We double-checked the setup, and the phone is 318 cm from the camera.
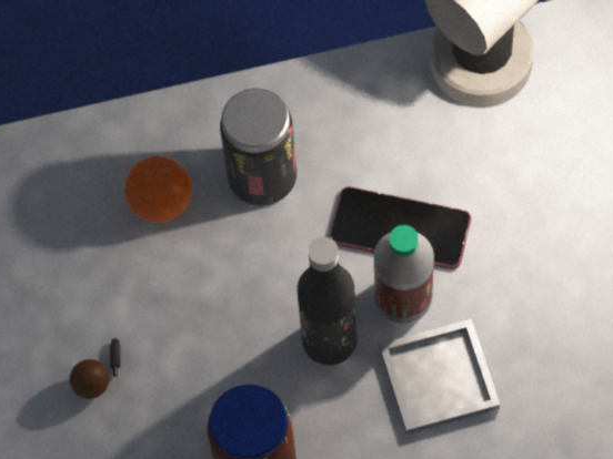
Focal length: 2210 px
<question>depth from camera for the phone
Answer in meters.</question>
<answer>3.18</answer>
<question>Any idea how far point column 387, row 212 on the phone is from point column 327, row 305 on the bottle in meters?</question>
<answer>0.3</answer>
